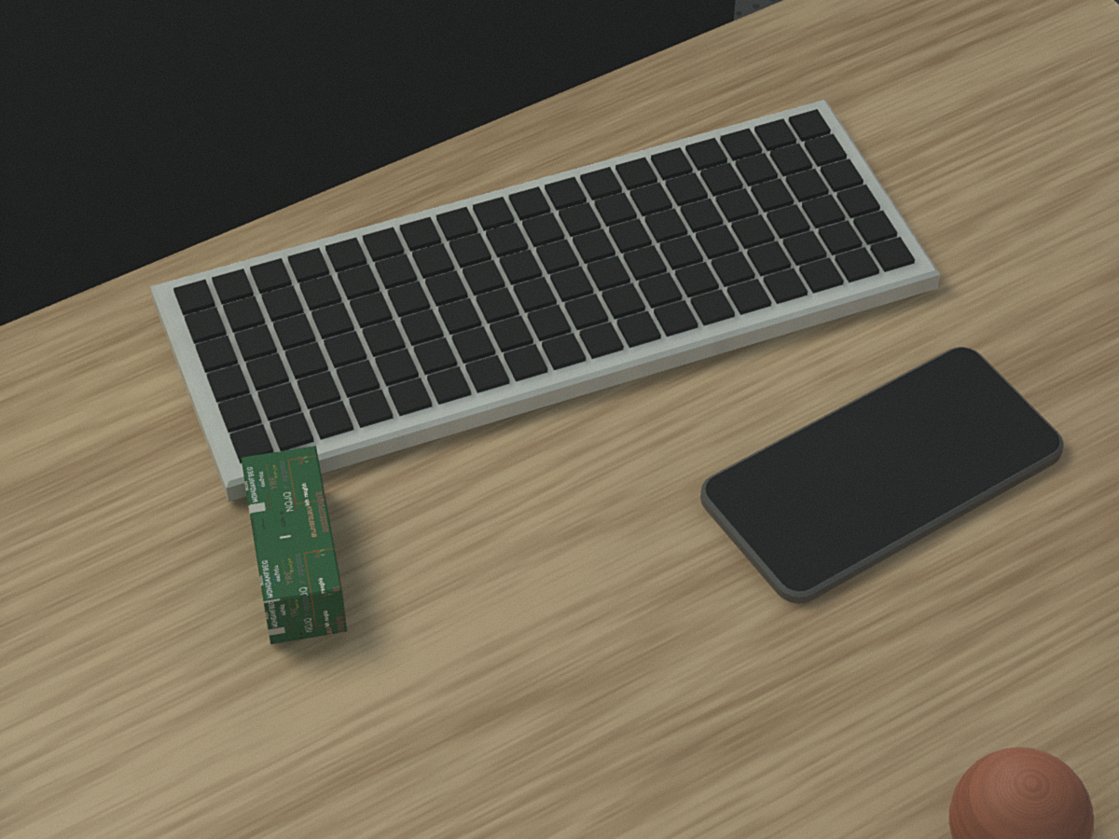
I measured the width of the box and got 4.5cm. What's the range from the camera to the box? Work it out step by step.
Physical span = 4.5 cm (given)
Edges: (255, 551), (332, 538)
Span in the image = √((332 − 255)² + (551 − 538)²) = 78 px
Focal length ≈ 2390 px
Distance = focal length × physical span ÷ span in the image = 2390 × 4.5 ÷ 78 = 137.9 cm
